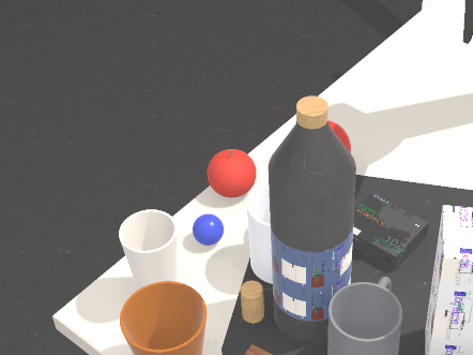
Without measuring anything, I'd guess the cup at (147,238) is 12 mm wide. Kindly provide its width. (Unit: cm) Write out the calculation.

Distance from the camera ≈ 99.9 cm
Edges: (125, 253), (177, 242)
Size in the image = √((177 - 125)² + (253 - 242)²) = 53 px
Focal length ≈ 900 px
Physical size = distance from the camera · size in the image / focal length = 99.9 · 53 / 900 = 5.9 cm
